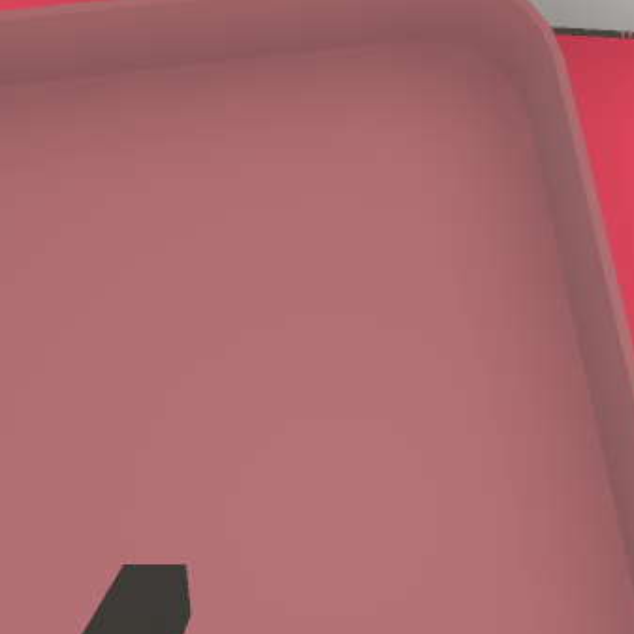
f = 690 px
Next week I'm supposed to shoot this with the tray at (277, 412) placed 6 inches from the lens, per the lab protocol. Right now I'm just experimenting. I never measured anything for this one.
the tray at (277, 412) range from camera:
8 inches
